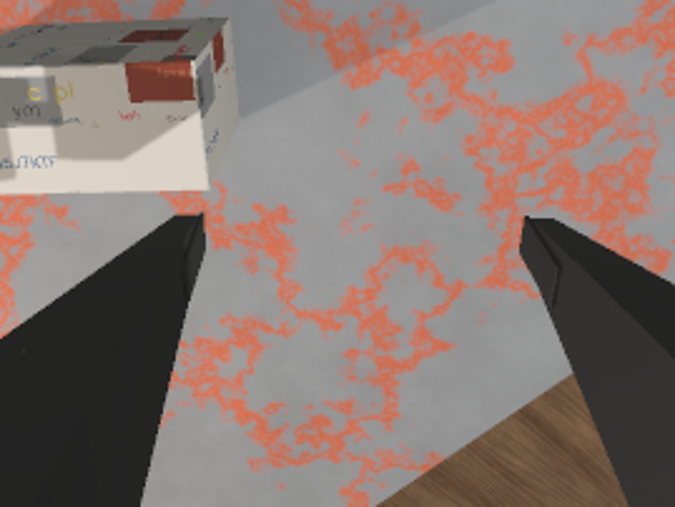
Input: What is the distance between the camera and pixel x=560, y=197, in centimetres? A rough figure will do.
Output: Approximately 40 cm.
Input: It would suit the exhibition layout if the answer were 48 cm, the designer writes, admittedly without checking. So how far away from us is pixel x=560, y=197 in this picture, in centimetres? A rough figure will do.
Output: Approximately 40 cm.
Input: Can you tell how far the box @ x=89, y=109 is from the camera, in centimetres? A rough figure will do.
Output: Approximately 27 cm.
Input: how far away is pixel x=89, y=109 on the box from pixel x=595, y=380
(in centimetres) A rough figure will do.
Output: Approximately 24 cm.
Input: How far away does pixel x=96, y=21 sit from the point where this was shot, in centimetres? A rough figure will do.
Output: Approximately 35 cm.
